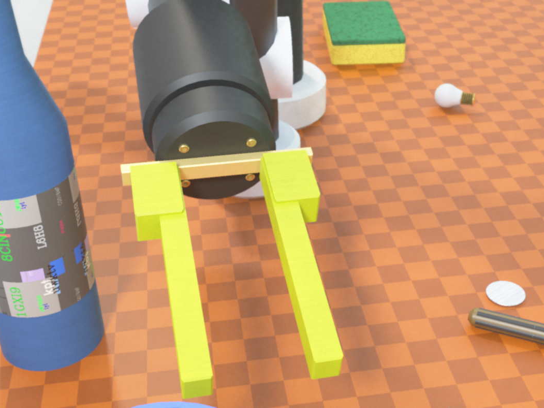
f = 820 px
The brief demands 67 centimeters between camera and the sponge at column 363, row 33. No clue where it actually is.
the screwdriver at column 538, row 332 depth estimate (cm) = 47.3
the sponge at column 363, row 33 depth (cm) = 82.9
